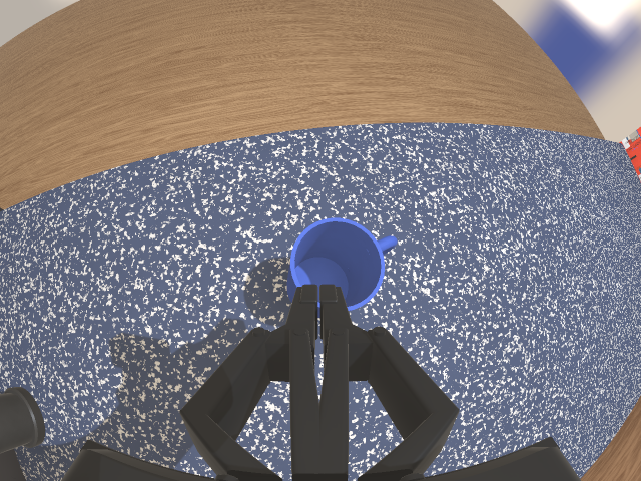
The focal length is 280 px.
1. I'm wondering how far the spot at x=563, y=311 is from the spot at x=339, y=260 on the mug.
About 41.2 centimetres.
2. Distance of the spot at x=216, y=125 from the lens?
Somewhere near 140.1 centimetres.
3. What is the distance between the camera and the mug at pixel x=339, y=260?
It's 30.3 centimetres away.
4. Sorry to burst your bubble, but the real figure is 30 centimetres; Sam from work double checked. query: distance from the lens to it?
That's 30 centimetres.
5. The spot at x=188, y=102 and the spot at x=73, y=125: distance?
88.9 centimetres
